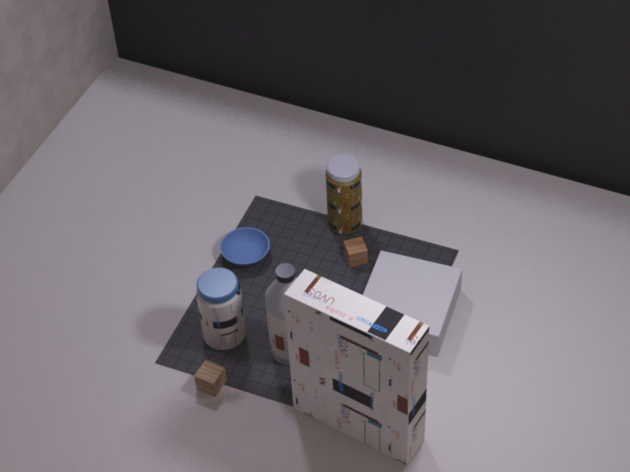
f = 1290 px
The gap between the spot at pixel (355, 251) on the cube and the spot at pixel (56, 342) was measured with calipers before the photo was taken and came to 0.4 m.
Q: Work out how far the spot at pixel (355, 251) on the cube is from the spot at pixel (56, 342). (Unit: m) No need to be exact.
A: 0.4 m
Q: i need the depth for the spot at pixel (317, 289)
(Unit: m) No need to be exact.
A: 1.4 m
